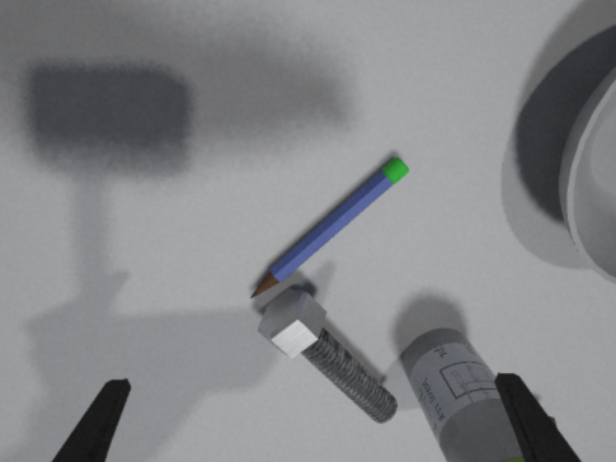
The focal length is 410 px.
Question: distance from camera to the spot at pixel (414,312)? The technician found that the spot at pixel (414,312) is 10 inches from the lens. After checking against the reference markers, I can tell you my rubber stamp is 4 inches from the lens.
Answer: 10 inches.

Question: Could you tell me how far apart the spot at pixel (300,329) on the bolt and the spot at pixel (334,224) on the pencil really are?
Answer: 2 inches.

